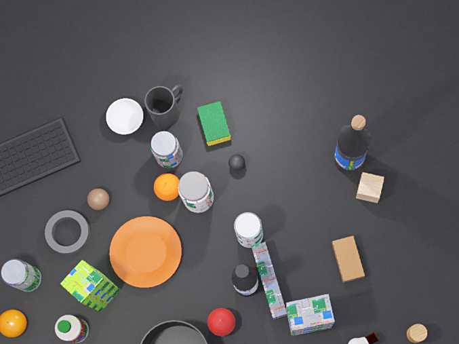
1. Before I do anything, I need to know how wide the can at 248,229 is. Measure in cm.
approximately 6 centimeters
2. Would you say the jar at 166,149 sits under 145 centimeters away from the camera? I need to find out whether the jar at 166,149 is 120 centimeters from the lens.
nope
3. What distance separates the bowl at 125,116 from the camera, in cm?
approximately 215 centimeters
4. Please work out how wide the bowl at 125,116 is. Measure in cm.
approximately 9 centimeters
